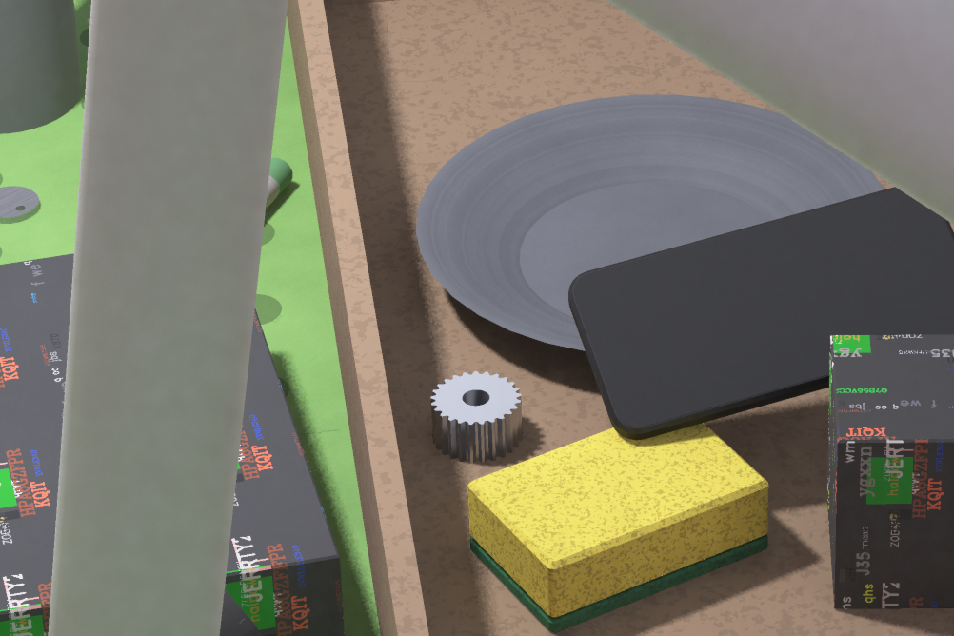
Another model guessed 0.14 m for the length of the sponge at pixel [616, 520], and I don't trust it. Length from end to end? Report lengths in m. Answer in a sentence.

My estimate is 0.1 m.

